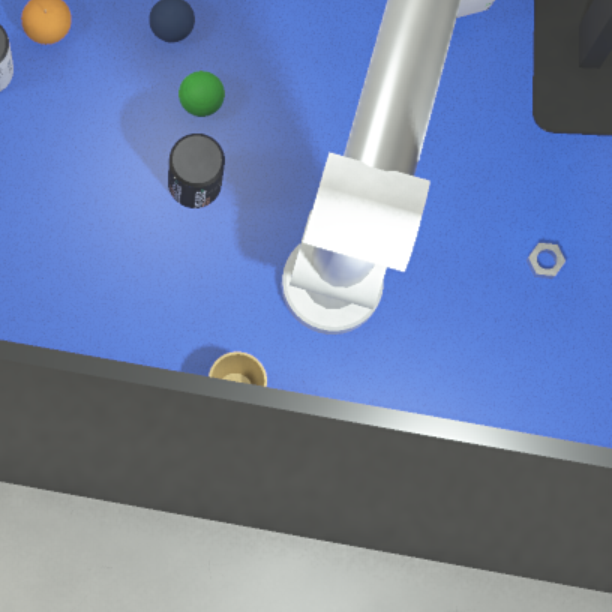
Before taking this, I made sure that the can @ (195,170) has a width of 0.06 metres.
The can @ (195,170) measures 0.06 metres across.
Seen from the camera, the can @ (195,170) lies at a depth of 2.83 metres.
